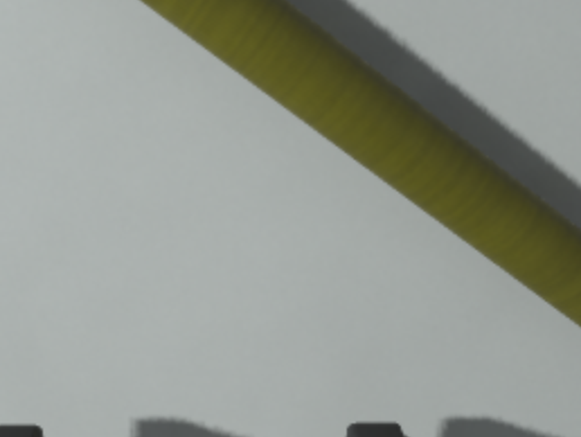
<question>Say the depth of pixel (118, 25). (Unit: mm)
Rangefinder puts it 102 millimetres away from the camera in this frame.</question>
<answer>102 millimetres</answer>
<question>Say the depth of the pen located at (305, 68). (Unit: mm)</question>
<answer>95 millimetres</answer>
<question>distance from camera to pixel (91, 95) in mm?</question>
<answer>105 millimetres</answer>
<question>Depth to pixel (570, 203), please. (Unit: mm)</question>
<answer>118 millimetres</answer>
